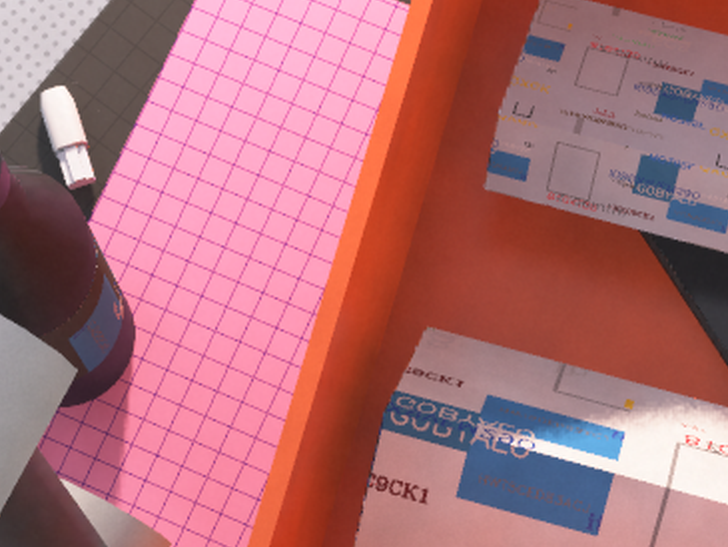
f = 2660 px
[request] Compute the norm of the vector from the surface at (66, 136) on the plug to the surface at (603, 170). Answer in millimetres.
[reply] Approximately 227mm.
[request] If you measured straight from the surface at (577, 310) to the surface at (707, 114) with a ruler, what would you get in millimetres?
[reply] Approximately 100mm.
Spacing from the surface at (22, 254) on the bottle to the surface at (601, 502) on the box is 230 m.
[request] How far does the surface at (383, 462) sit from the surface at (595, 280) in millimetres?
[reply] Approximately 157mm.
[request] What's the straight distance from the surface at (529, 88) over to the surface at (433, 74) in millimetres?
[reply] Approximately 46mm.
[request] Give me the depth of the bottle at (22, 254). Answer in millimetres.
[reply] Approximately 922mm.
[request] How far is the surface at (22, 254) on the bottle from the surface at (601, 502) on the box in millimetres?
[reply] Roughly 226mm. The 230 m figure must have the wrong number or unit.
